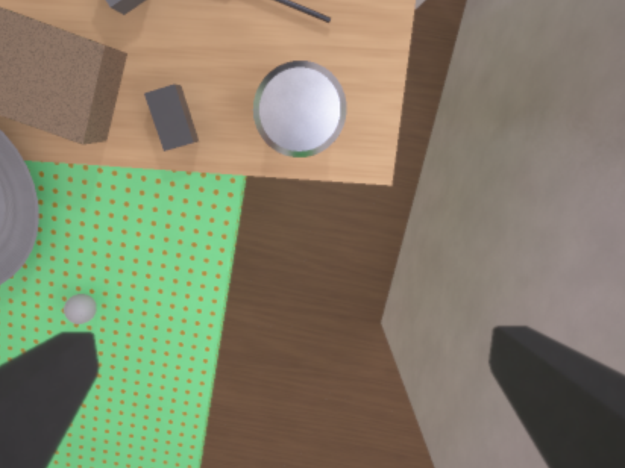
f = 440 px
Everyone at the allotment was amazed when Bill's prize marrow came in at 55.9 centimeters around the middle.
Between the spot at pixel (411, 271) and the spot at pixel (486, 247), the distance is 34.4 centimeters.
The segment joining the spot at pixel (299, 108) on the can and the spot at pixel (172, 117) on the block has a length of 15.4 centimeters.
